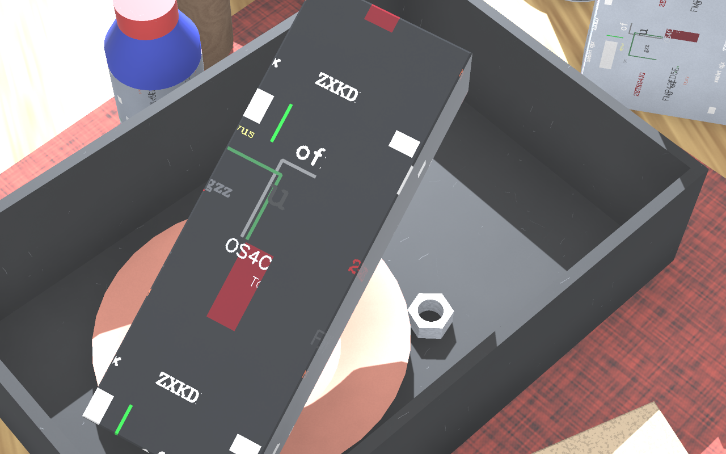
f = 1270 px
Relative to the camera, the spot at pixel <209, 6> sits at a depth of 0.675 metres.
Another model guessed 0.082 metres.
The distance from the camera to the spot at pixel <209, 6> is 0.675 metres.
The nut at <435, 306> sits 0.615 metres from the camera.
